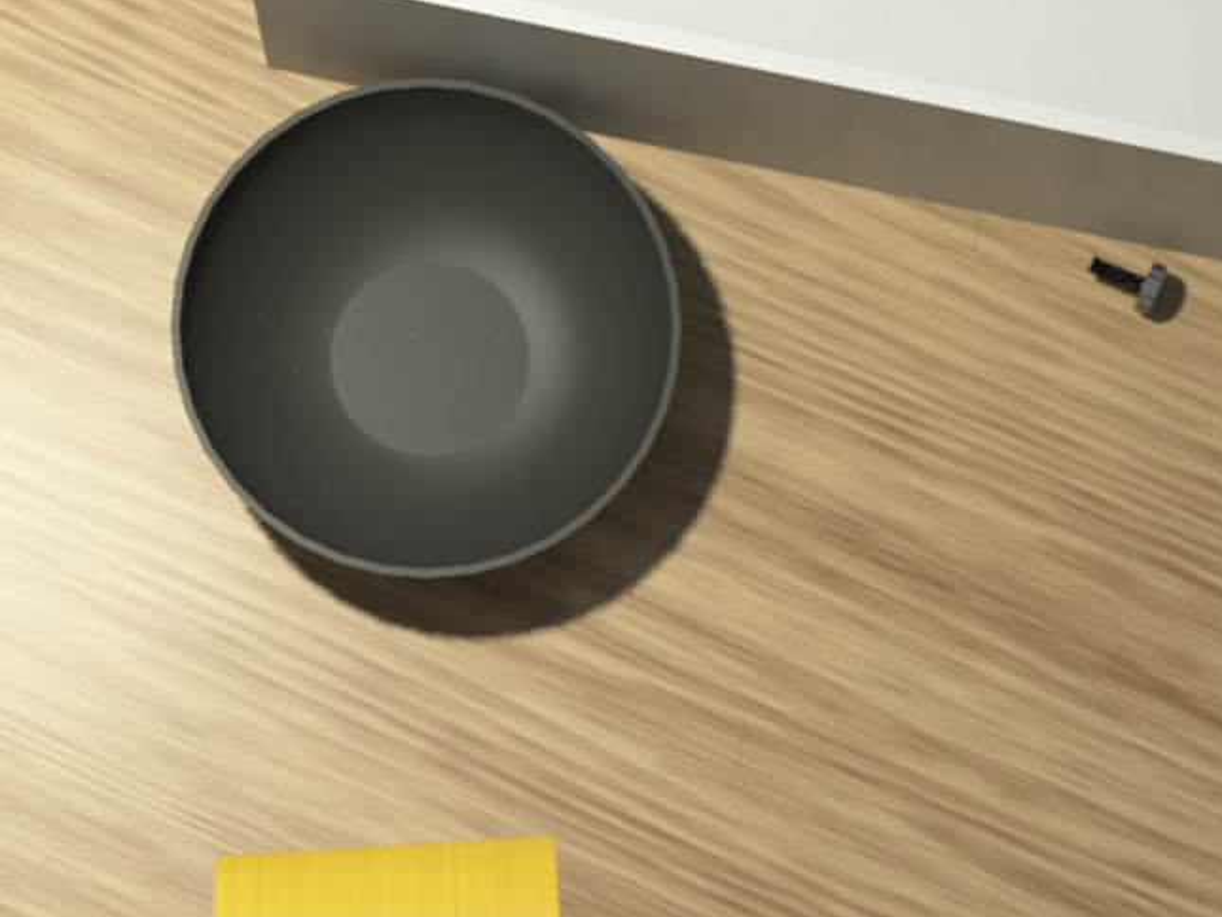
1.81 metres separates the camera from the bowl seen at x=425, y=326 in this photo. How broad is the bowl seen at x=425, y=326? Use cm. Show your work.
Distance from the camera: about 181.0 cm (your figure)
Edge pixels: (247, 150), (602, 505)
Apparent span = sqrt((602 - 247)^2 + (505 - 150)^2) = 502 px
Focal length: about 4570 px
True span = distance from the camera * apparent span / focal length = 181.0 * 502 / 4570 = 19.9 cm
